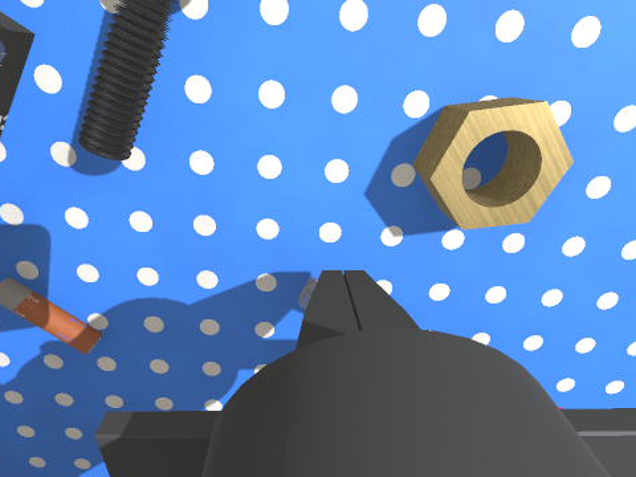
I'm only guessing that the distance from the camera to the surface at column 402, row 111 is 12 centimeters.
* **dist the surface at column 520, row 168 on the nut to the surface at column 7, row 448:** 28 centimeters.
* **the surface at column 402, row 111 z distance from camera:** 13 centimeters.
